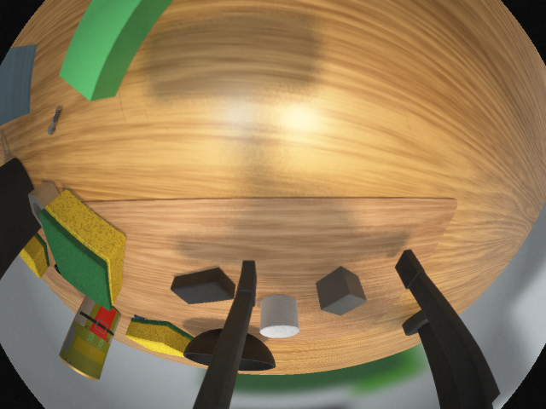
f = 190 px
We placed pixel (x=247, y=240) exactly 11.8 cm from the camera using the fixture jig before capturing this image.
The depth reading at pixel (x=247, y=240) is 11.8 cm.
